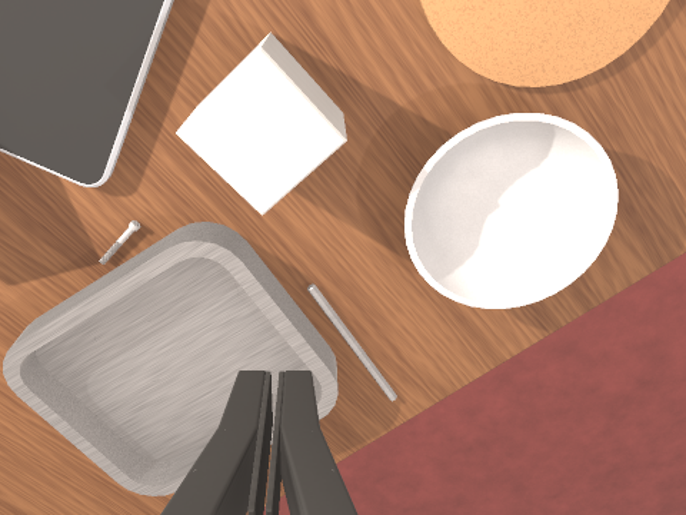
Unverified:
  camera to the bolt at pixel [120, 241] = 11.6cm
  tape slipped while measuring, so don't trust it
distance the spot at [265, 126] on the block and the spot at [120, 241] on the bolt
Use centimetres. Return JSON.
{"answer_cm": 10.2}

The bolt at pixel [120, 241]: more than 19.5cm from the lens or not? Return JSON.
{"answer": true}

